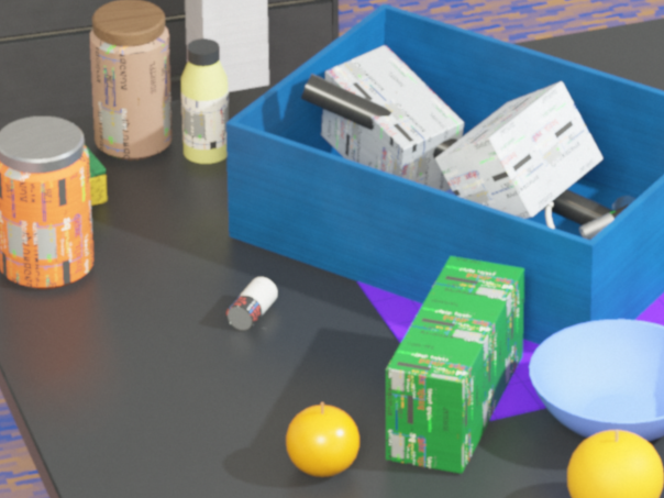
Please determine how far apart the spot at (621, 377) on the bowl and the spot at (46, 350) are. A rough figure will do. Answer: It comes to 0.5 m.
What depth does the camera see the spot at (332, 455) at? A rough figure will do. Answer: Approximately 3.4 m.
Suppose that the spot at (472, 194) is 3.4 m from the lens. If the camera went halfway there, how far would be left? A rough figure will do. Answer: It works out to 1.7 m.
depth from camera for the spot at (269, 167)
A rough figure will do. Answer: The camera is 3.5 m from the spot at (269, 167).
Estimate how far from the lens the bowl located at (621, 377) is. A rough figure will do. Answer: The depth is 3.3 m.
